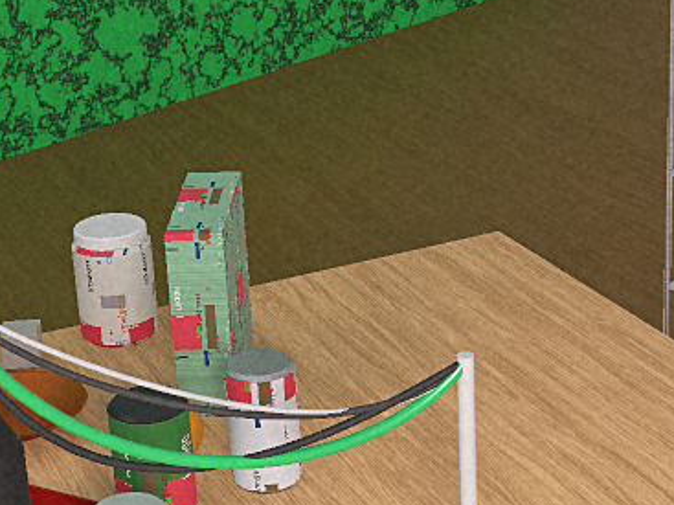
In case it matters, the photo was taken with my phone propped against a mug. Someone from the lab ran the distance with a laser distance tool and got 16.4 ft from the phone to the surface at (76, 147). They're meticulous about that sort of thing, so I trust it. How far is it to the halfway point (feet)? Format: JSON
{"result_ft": 8.2}
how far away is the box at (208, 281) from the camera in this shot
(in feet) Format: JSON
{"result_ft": 6}
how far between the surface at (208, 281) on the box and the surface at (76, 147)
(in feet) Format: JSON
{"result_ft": 10.6}
